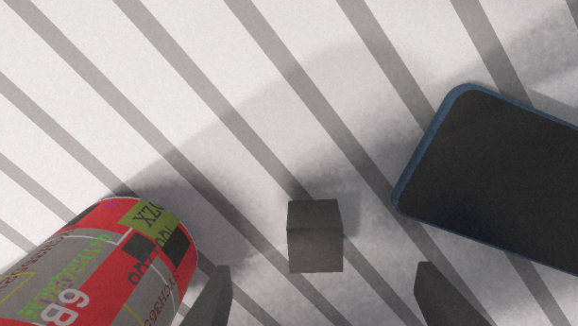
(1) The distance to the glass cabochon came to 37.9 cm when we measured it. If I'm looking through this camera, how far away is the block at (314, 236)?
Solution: I'd say 14.7 cm.
